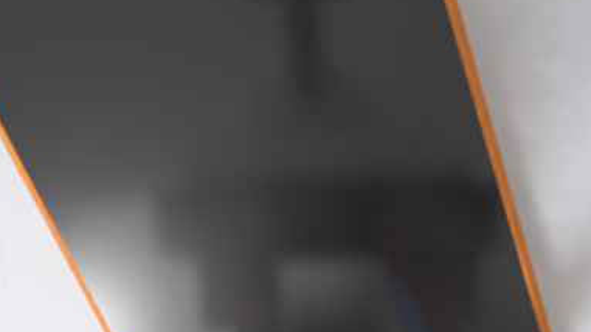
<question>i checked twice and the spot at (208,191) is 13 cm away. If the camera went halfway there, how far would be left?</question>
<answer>Going by the figure you gave, it's 6.5 cm.</answer>
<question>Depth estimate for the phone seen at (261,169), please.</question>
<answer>That's 12.9 cm.</answer>
